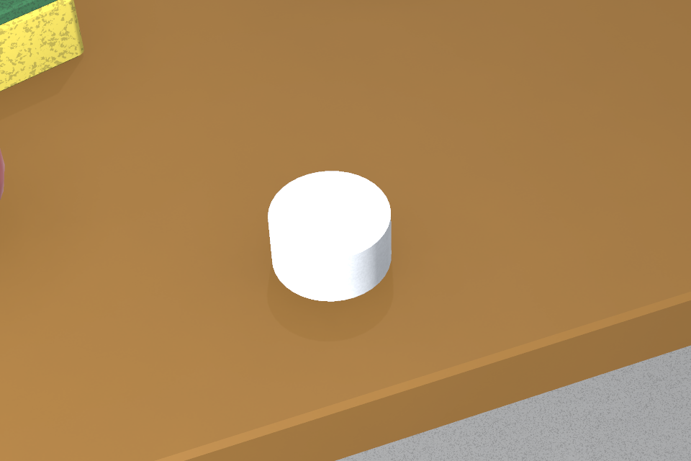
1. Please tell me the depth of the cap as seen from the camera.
Roughly 49.2 centimetres
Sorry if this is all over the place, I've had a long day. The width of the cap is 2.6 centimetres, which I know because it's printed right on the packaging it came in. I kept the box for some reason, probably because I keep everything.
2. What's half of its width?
1.3 centimetres
